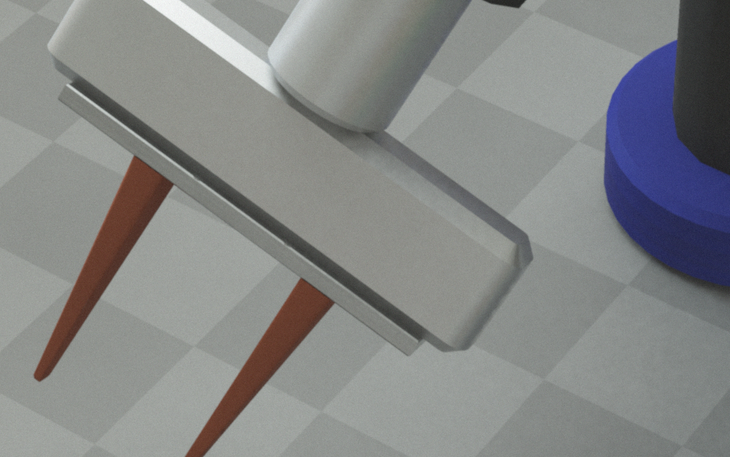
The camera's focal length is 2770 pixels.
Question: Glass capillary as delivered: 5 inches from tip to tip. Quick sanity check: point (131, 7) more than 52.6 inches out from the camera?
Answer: no

